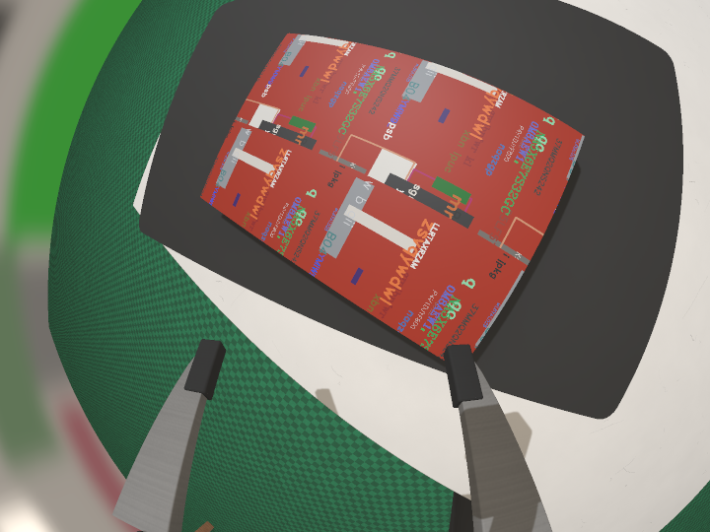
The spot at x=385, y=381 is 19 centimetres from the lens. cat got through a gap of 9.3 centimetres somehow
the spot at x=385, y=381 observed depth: 19 centimetres.
